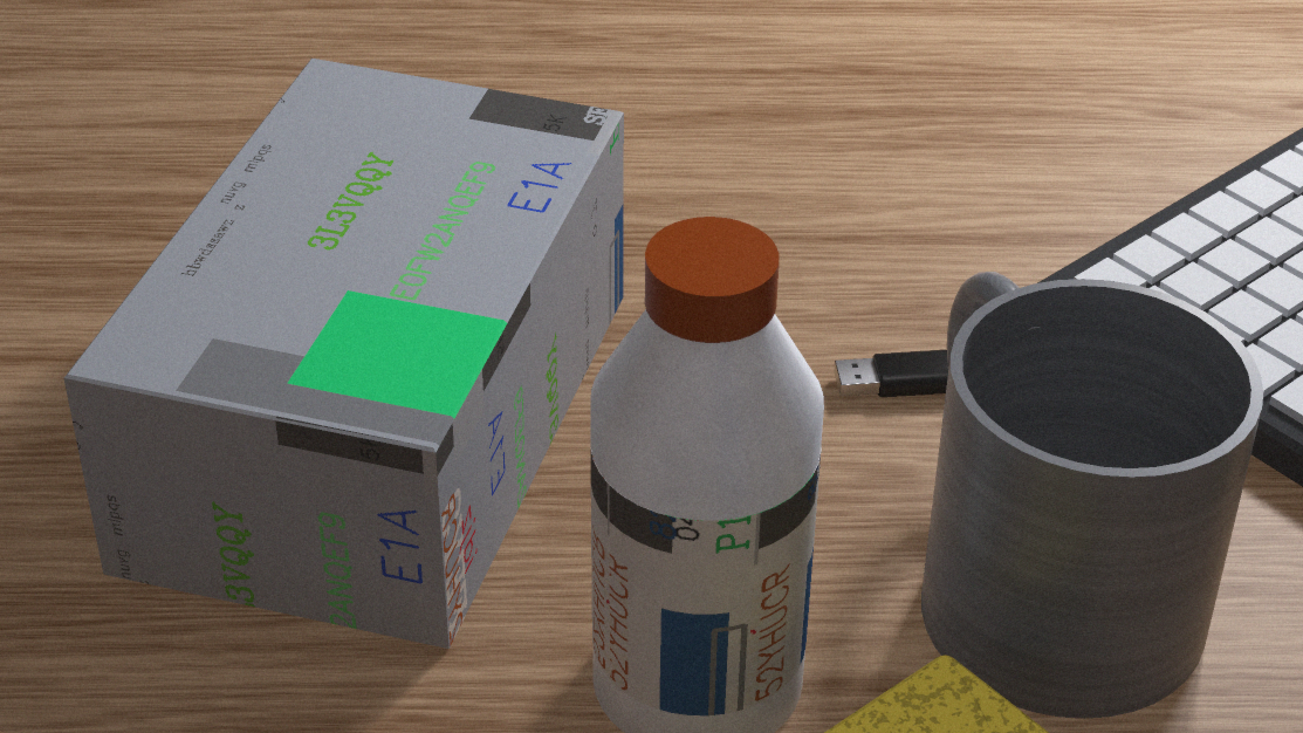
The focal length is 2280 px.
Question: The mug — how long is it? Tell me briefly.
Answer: Around 11.4 centimetres long.

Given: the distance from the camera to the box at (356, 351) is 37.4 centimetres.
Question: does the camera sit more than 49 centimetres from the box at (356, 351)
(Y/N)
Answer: N

